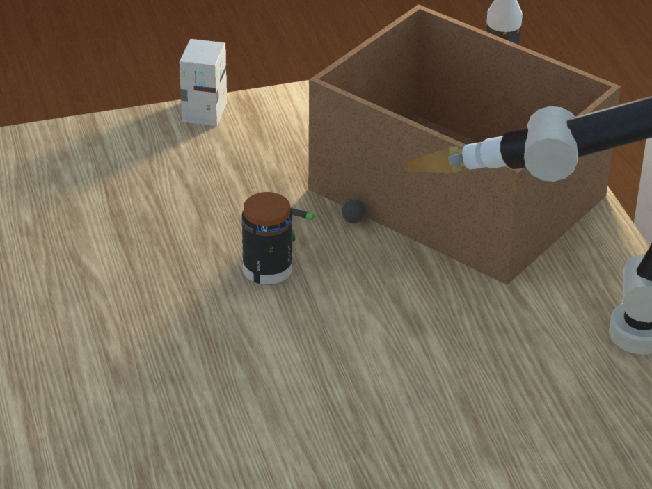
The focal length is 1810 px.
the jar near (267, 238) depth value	2.77 meters.
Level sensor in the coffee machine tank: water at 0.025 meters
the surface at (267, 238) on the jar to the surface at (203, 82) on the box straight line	0.46 meters.
